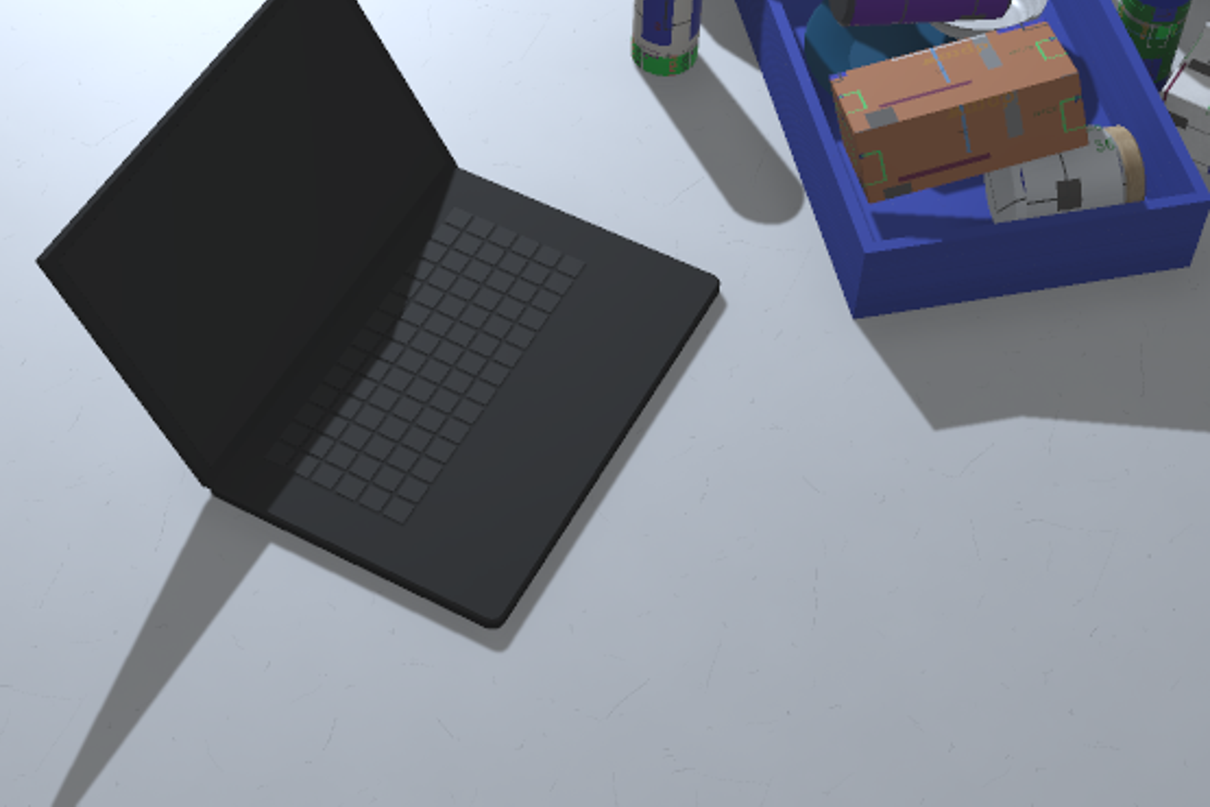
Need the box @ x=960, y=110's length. around 0.6 feet
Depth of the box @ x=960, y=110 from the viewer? About 5.7 feet.
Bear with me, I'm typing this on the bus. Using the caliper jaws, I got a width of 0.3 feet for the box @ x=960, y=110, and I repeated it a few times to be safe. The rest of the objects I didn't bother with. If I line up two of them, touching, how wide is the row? Going by the figure you gave, it's 0.6 feet.
